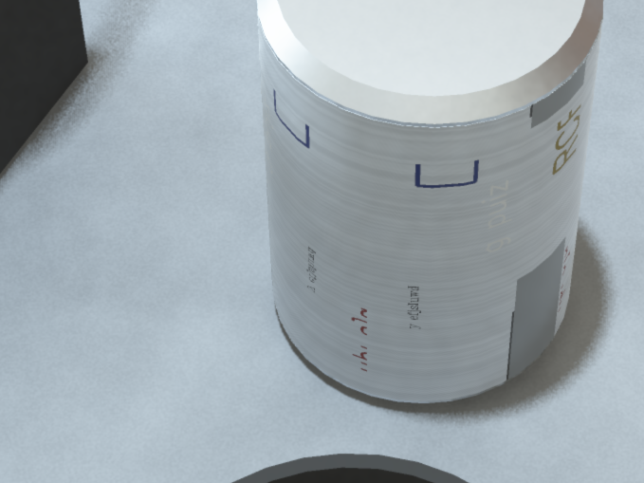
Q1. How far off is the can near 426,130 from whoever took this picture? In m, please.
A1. About 0.45 m.

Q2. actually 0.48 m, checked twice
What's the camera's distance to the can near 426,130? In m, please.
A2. 0.48 m.

